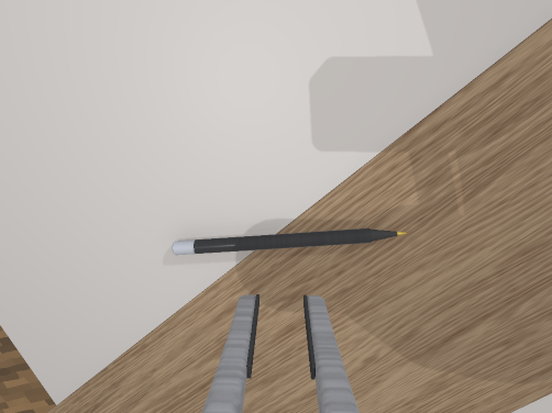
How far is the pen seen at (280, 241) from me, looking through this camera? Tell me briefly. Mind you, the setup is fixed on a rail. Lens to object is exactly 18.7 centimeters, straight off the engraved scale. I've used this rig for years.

Depth: 18.7 centimeters.

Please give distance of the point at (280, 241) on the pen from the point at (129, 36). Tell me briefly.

It comes to 13.4 centimeters.

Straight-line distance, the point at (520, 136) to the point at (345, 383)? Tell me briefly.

I get 16.8 centimeters.

